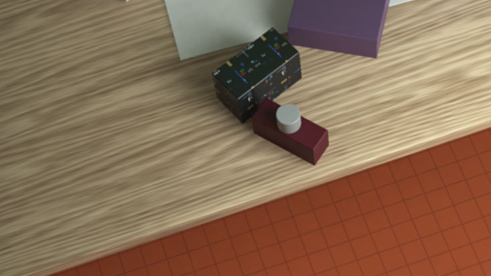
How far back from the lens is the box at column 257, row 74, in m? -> 1.9 m.
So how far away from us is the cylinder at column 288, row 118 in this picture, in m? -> 1.86 m.
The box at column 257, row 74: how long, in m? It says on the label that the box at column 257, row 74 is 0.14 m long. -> 0.14 m.
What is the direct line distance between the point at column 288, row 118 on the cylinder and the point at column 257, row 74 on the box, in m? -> 0.09 m.
